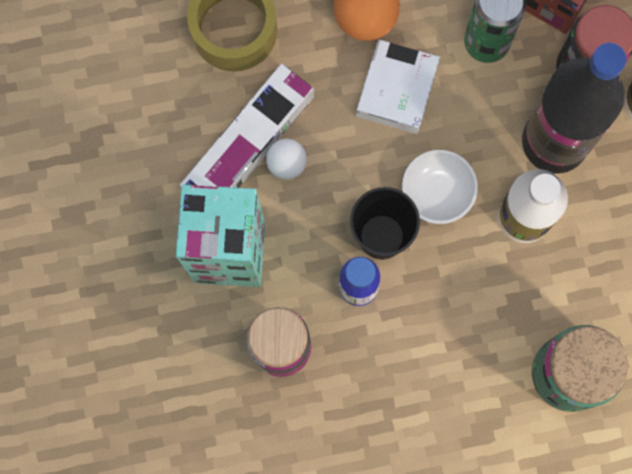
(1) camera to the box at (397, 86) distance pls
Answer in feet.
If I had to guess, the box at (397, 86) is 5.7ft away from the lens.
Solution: 4.9ft
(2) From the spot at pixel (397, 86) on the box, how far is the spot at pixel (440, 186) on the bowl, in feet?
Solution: 0.4ft
